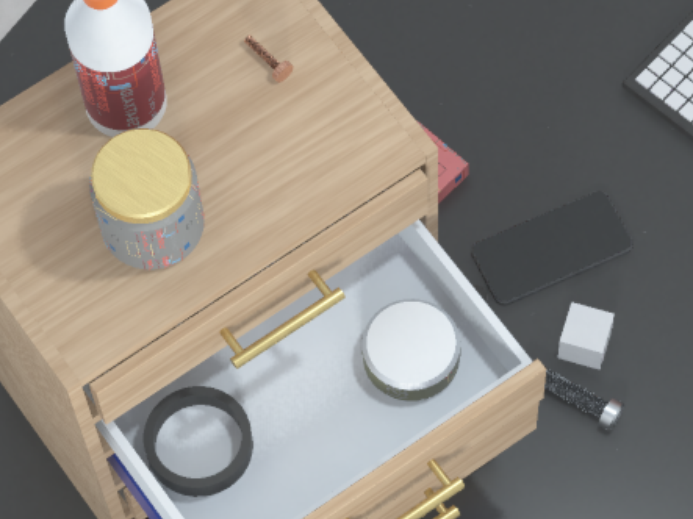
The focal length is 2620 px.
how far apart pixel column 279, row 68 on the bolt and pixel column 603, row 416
About 0.54m
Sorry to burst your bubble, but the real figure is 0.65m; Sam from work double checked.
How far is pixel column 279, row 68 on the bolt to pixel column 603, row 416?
0.65m
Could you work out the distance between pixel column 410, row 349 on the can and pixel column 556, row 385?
About 0.39m
